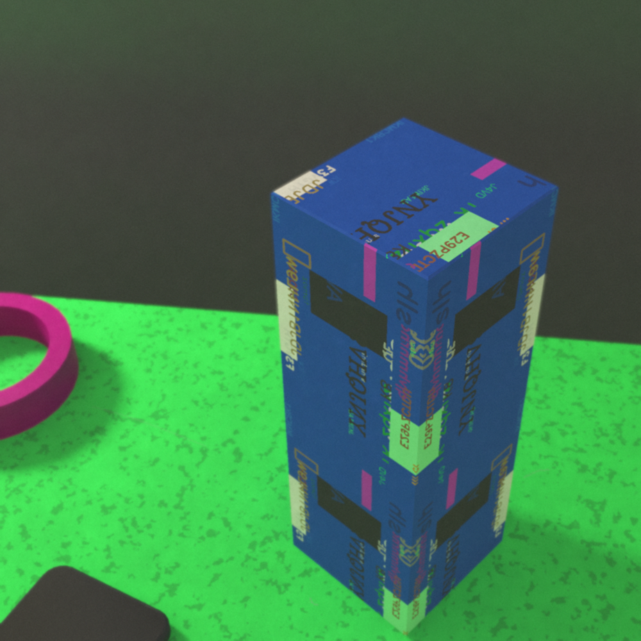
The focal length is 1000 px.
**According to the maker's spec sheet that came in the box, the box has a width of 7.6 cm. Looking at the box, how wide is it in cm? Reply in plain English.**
It's 7.6 cm, as stated.

